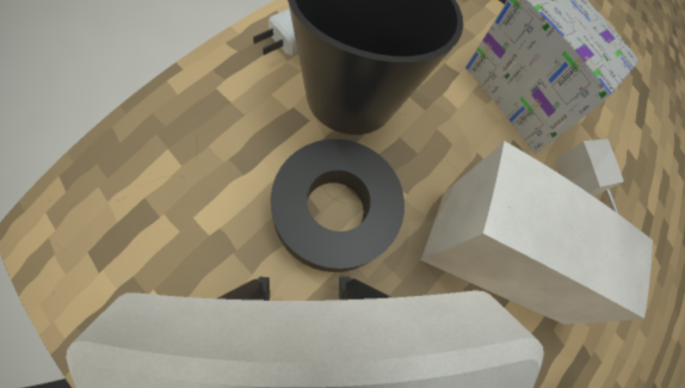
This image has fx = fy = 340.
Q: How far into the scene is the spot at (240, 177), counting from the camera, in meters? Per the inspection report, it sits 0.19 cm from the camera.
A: 0.19 cm can't be right. It looks like about 0.19 m.
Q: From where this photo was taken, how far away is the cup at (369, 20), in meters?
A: 0.19 m.
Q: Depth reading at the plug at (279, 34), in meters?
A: 0.21 m.
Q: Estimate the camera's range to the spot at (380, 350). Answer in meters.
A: 0.06 m.
